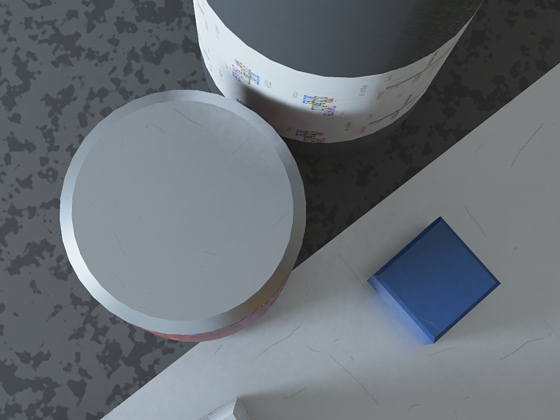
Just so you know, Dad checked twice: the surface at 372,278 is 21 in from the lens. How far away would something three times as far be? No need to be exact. 63 in.
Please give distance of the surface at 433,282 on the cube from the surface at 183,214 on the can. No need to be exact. About 5 in.
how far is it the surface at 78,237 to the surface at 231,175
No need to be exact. About 2 in.
